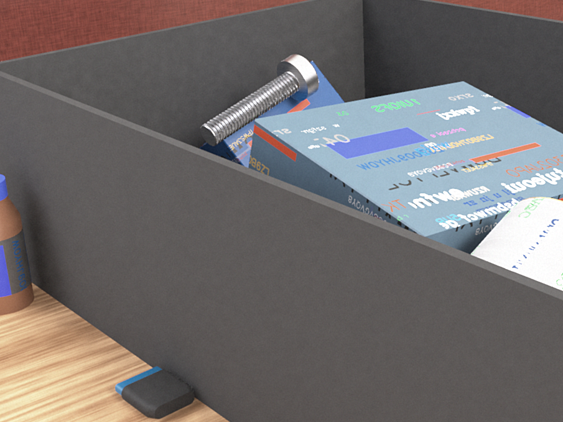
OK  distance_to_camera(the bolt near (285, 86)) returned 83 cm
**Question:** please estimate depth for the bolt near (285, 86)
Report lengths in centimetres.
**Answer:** The depth is 83 cm.

